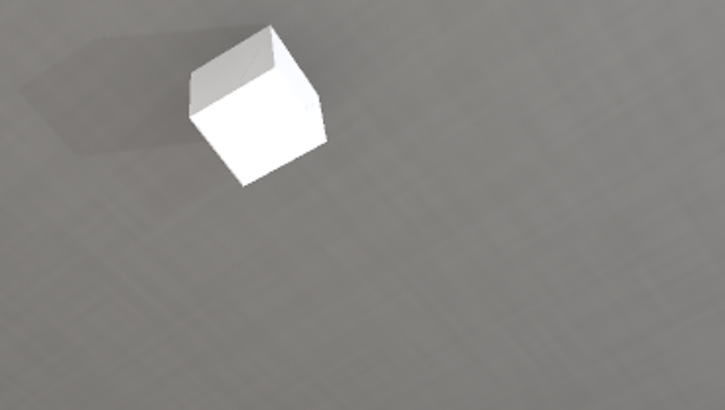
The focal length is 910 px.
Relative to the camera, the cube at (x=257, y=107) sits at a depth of 18.3 cm.
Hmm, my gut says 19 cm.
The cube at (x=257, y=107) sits 18.3 cm from the camera.
